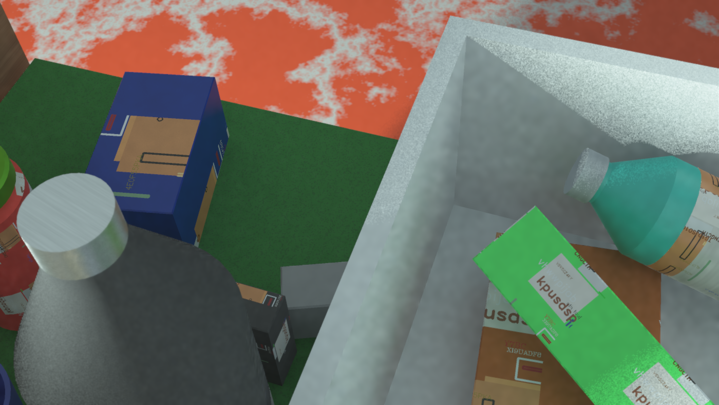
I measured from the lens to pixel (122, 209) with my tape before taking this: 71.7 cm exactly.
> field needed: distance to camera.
The answer is 71.7 cm.
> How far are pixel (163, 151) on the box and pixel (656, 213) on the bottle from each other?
Straight line: 40.7 cm.
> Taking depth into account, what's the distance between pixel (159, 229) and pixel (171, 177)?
4.6 cm
